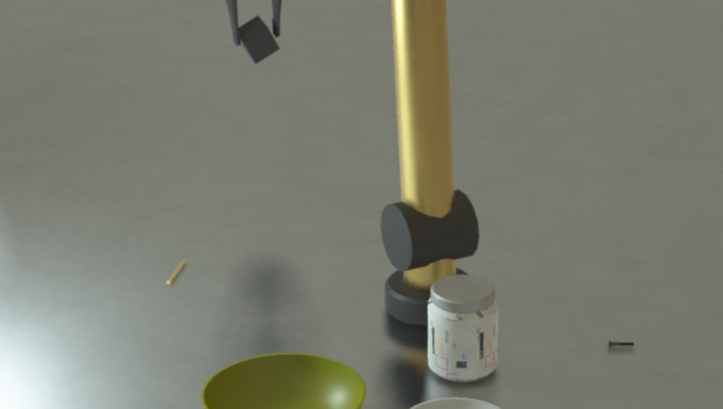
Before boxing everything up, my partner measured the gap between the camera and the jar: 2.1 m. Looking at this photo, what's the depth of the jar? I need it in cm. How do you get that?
Distance = 210.0 cm (as stated)
So the depth is 210.0 cm.
